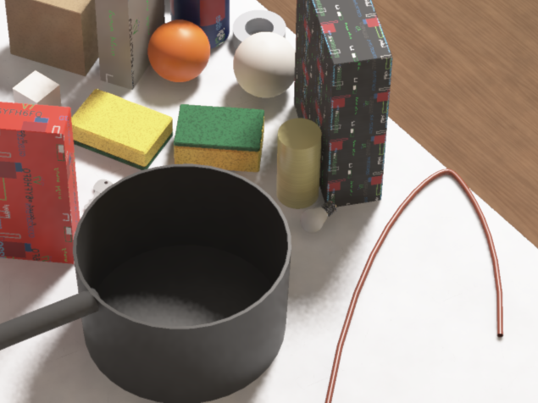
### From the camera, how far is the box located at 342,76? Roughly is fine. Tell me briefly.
It's 6 ft away.

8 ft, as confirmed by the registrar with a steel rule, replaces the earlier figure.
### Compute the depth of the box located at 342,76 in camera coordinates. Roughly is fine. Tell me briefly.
From what you told me, 8 ft.

